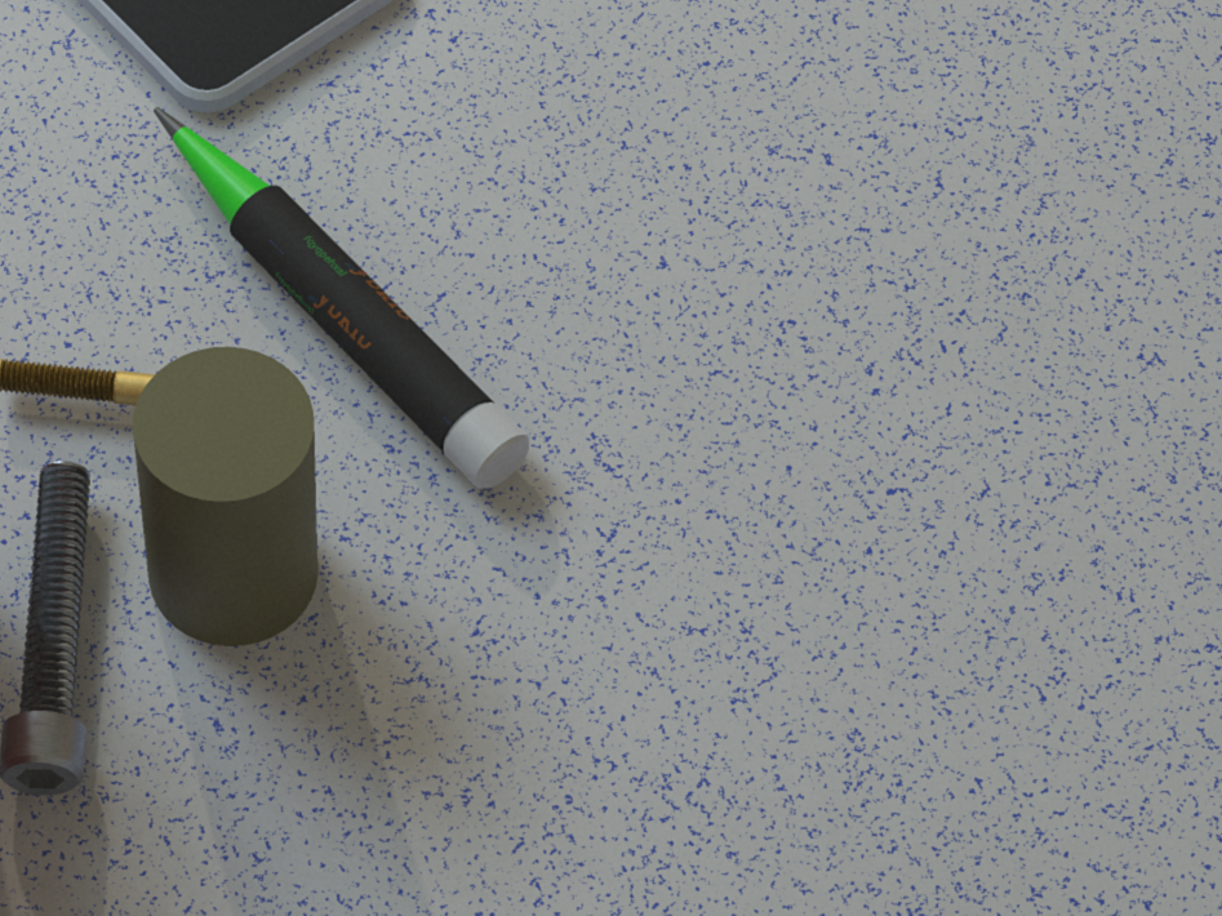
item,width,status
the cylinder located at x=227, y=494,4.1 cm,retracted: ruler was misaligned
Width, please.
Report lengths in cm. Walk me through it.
Distance ≈ 80.6 cm
Endpoints: (140, 499), (315, 494)
Size in the image = sqrt((315 - 140)^2 + (499 - 494)^2) = 175 px
Focal length ≈ 3750 px
Real size = distance * size in the image / focal length = 80.6 * 175 / 3750 = 3.8 cm
